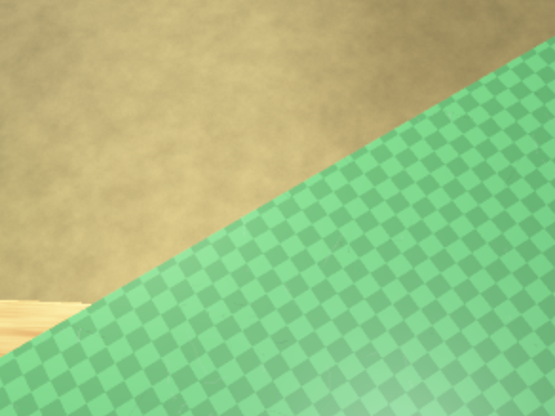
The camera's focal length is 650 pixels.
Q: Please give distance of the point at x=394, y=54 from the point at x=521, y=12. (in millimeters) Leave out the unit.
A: 310
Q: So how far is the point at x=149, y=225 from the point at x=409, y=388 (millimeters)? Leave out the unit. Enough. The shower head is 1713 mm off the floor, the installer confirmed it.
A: 1023
